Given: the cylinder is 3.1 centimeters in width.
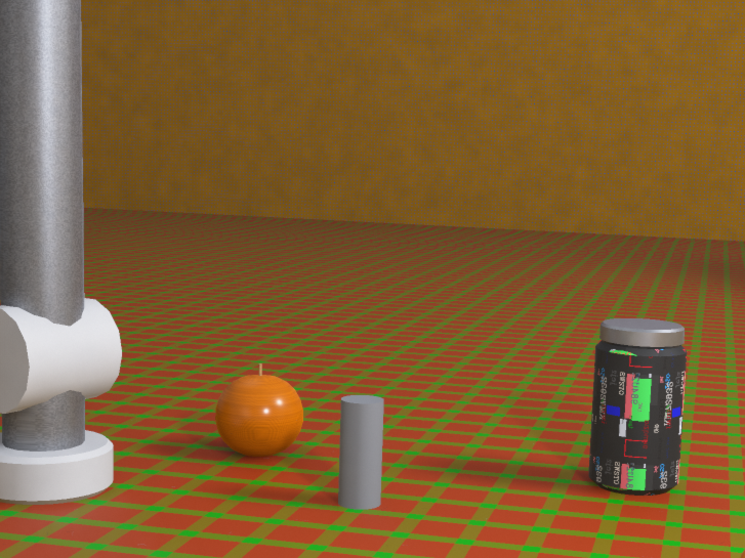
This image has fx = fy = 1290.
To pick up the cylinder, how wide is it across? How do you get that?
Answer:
Real size = 3.1 cm (as stated)
There's nothing to calculate: the width is 3.1 cm.
